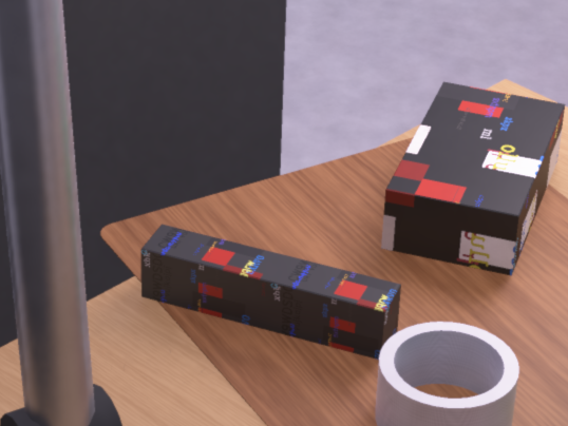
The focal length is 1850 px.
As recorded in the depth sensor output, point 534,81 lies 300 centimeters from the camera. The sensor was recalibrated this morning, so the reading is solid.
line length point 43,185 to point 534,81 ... 220.2 centimeters.
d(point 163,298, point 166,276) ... 1.9 centimeters.
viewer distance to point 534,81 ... 300 centimeters.
